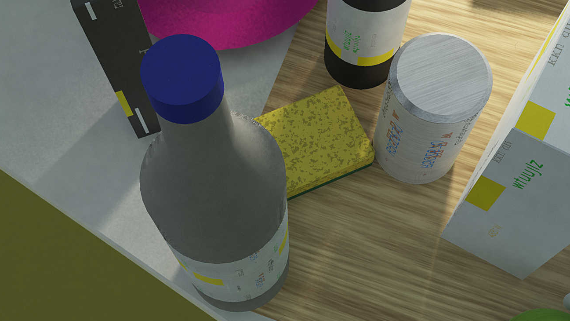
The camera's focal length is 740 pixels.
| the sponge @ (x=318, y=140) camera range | 0.567 metres |
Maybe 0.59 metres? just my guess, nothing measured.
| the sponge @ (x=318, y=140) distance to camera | 0.567 metres |
